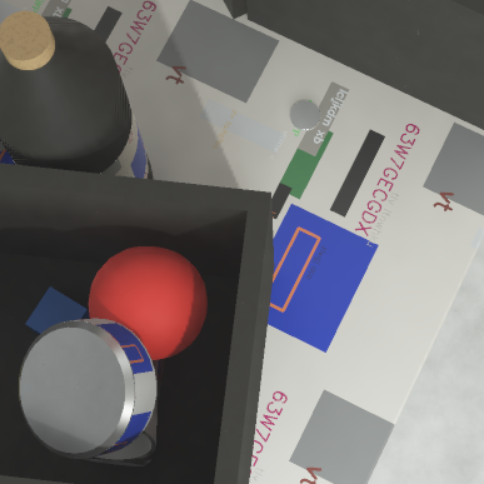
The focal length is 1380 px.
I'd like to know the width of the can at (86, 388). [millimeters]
87
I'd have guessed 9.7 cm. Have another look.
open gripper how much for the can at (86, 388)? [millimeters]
87
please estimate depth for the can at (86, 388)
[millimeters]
845
